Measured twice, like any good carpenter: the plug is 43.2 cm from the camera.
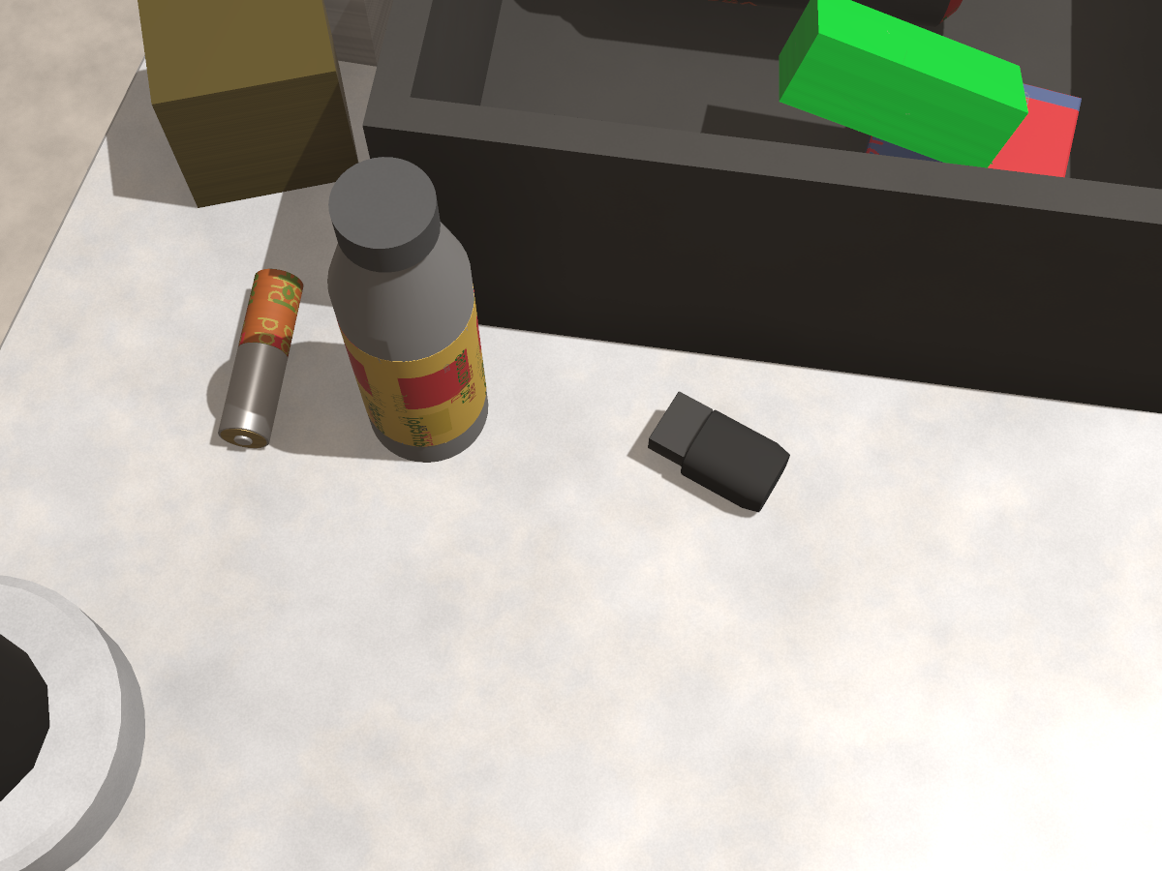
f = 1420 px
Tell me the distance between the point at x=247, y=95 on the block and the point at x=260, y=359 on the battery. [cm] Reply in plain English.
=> It comes to 8.2 cm.
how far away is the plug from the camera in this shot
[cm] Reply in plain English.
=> The stated value is 43.2 cm.
